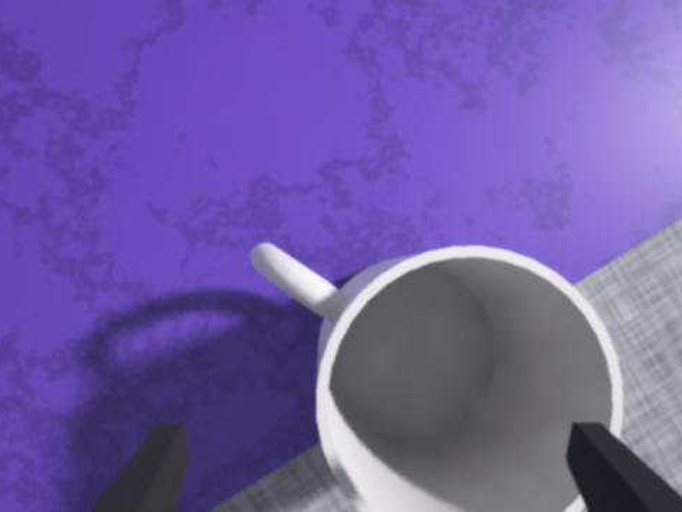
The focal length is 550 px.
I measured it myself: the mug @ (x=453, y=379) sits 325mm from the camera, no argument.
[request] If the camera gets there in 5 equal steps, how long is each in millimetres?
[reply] 65mm
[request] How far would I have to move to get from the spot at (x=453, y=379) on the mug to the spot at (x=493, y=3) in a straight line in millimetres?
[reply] roughly 229mm
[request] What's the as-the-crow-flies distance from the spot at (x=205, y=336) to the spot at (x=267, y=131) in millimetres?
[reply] roughly 127mm
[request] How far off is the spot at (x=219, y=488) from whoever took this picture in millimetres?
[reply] roughly 324mm
